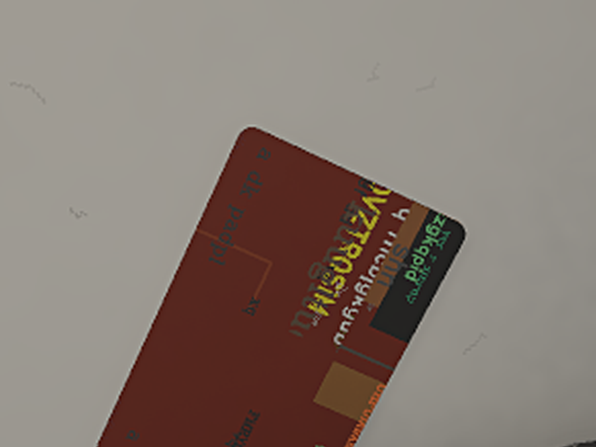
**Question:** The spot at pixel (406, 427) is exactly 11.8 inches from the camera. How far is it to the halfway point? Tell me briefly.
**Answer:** That would be 5.9 inches.

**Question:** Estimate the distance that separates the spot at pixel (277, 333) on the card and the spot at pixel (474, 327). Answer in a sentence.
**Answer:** A straight line from the spot at pixel (277, 333) on the card to the spot at pixel (474, 327) would be 2.3 inches long.

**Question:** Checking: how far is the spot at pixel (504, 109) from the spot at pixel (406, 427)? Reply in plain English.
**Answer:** Straight-line distance, the spot at pixel (504, 109) to the spot at pixel (406, 427): 3.9 inches.

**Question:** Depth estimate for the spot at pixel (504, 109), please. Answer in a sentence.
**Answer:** The camera is separated from the spot at pixel (504, 109) by 10.8 inches.

